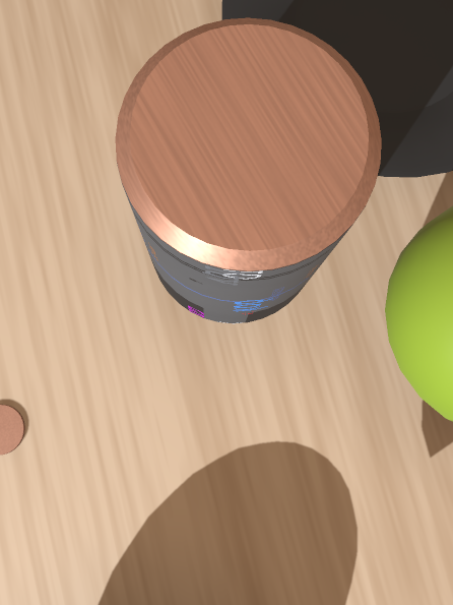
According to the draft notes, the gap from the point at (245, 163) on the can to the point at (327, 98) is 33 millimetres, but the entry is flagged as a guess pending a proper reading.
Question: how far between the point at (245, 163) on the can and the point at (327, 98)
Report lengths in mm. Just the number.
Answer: 26

